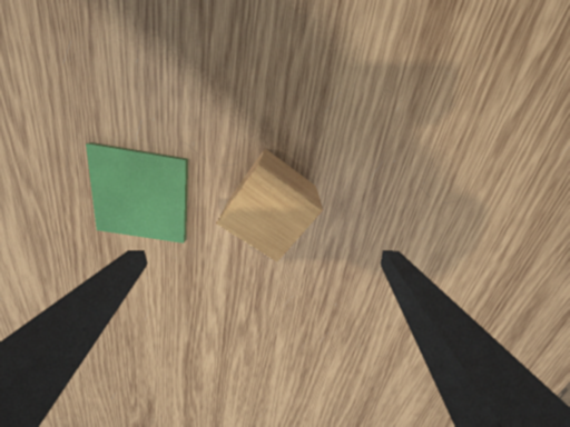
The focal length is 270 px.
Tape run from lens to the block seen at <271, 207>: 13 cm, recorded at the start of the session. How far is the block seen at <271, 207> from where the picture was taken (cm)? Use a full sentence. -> The distance from the camera to the block seen at <271, 207> is 13 centimetres.
